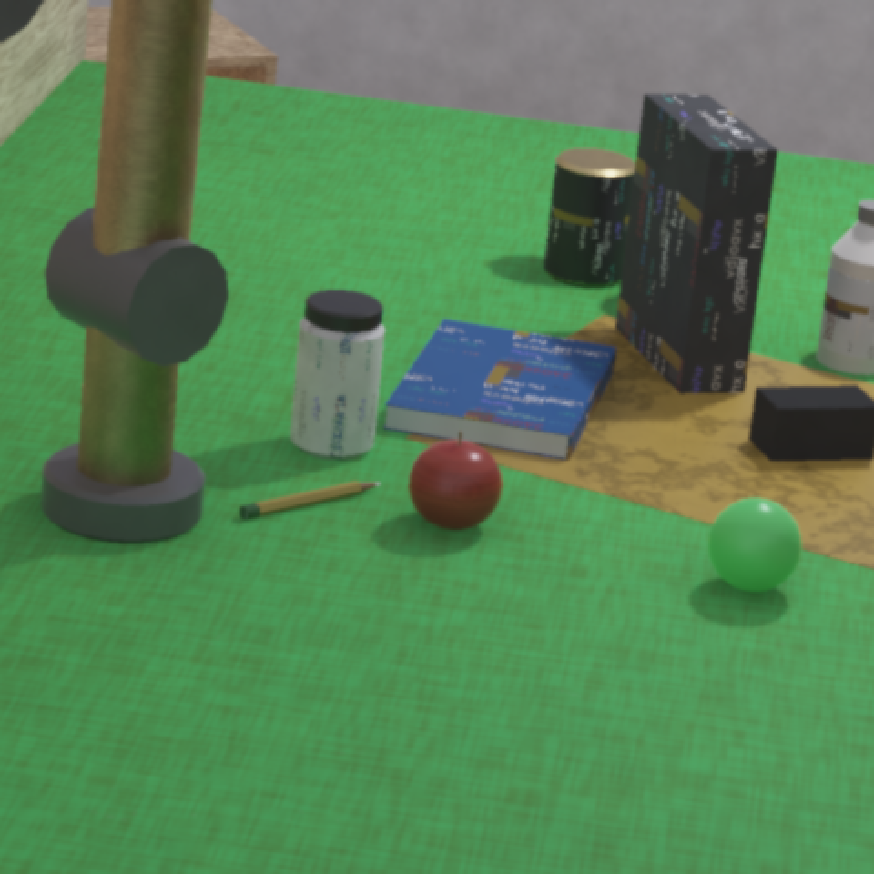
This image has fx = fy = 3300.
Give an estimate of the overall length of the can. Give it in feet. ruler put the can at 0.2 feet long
0.2 feet
